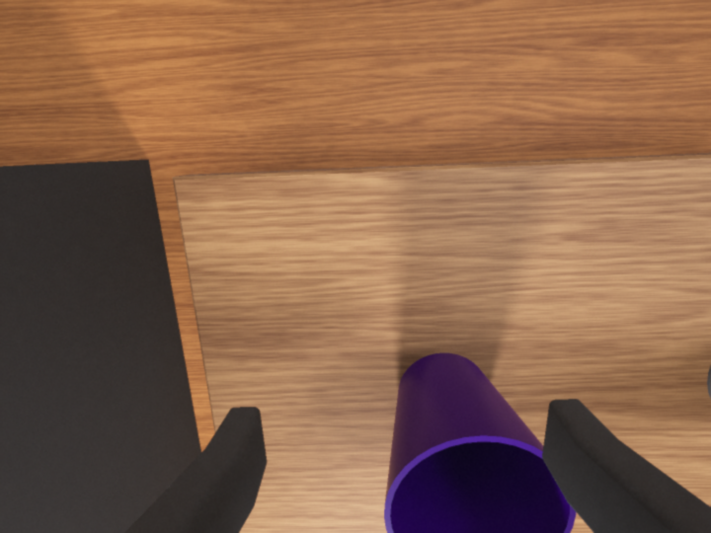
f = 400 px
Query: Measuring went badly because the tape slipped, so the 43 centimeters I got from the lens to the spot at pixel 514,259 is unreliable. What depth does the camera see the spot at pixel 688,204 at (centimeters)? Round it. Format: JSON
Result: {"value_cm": 24}
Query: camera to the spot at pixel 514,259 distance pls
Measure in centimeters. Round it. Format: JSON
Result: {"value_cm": 26}
